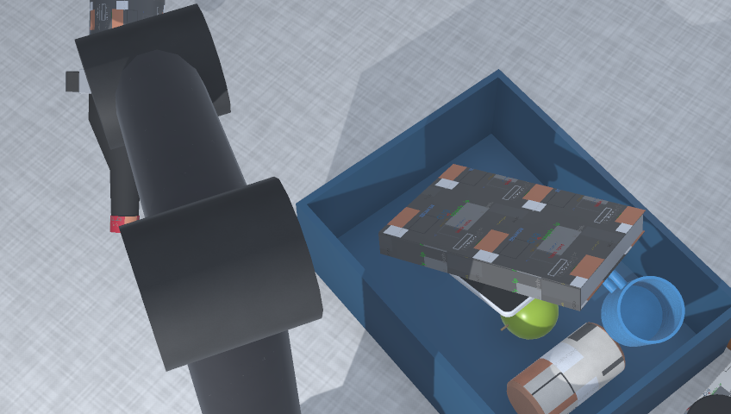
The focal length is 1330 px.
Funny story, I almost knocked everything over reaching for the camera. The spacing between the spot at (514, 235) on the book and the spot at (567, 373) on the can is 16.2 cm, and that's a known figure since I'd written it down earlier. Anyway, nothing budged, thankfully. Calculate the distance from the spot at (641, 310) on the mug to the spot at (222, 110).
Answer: ~58.4 cm
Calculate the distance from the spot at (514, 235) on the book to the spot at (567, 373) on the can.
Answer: 16.2 cm
